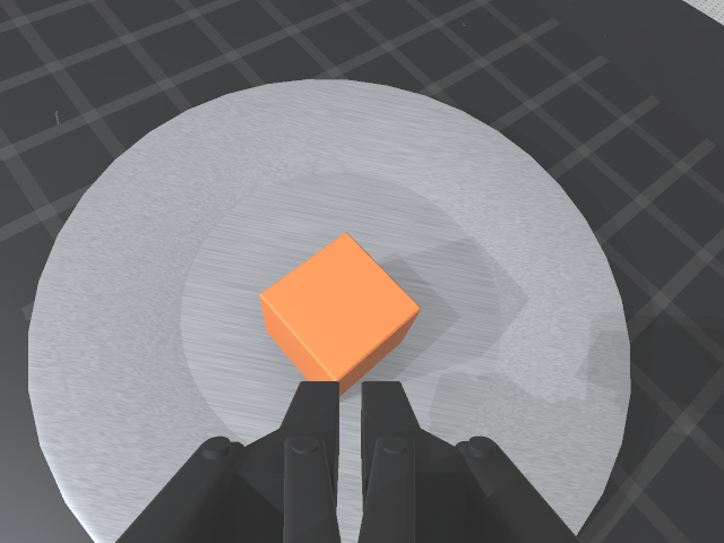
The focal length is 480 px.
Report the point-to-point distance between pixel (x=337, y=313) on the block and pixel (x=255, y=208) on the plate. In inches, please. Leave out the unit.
3
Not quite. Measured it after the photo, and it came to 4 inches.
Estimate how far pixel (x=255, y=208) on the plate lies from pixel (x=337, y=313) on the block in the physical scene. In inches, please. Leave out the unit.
4
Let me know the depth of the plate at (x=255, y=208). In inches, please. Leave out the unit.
10
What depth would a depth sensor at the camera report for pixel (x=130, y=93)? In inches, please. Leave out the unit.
12
